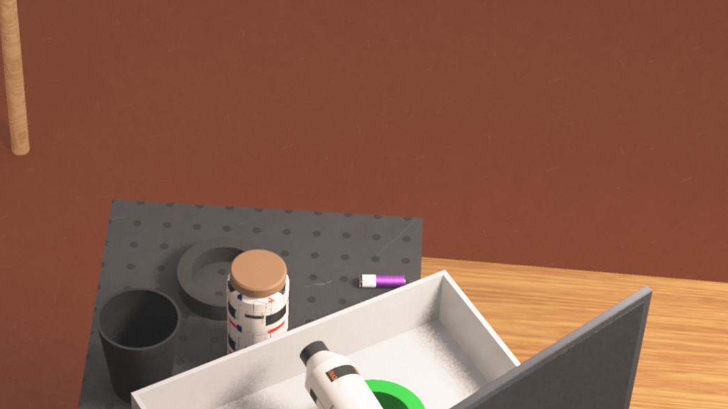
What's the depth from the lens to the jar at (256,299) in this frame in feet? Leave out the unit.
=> 7.9
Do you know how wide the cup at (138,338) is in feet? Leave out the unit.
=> 0.3
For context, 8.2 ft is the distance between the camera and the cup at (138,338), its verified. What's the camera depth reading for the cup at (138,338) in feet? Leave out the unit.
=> 8.2
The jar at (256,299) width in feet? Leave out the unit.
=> 0.2
